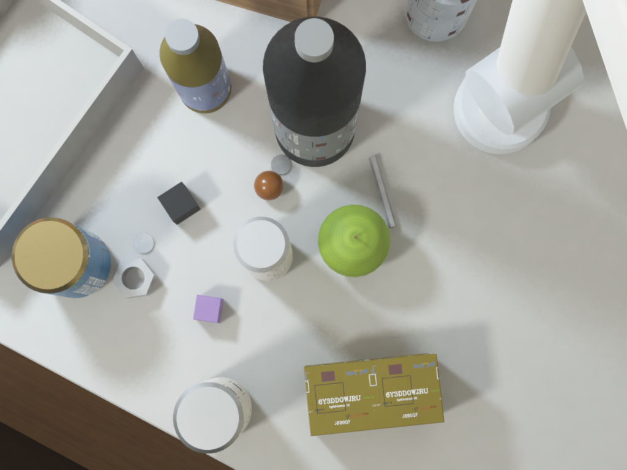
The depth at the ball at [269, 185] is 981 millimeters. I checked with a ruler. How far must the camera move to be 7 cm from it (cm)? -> That would be 91.1 cm.
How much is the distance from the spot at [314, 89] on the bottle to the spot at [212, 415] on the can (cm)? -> Straight line: 31.6 cm.
